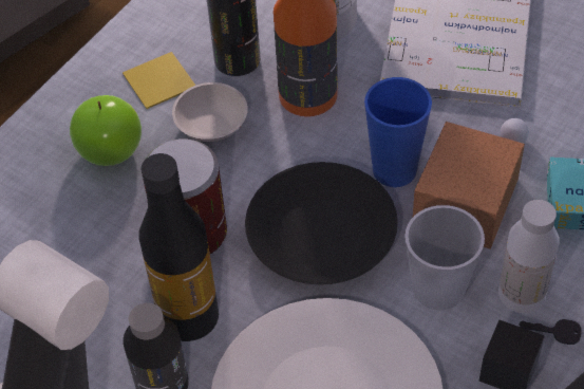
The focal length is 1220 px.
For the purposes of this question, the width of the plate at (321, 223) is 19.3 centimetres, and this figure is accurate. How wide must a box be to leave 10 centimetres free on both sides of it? 39.3 centimetres.
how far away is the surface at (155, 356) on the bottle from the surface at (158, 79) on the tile Around 52.6 centimetres.
